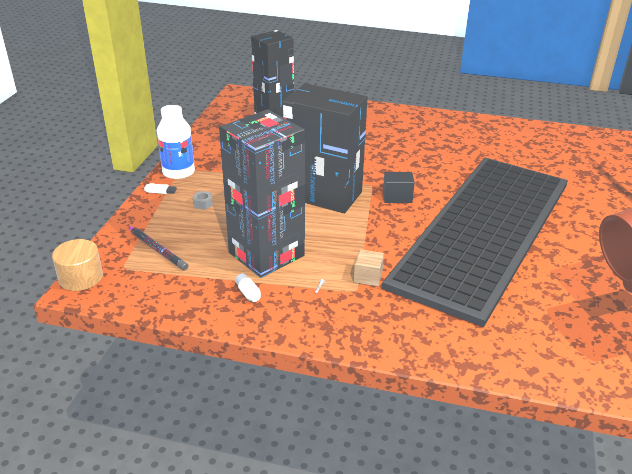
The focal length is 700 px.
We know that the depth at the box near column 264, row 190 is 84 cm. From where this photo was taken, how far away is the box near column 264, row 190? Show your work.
Depth ≈ 84.0 cm (from the question)
There's nothing to calculate: the depth is 84.0 cm.
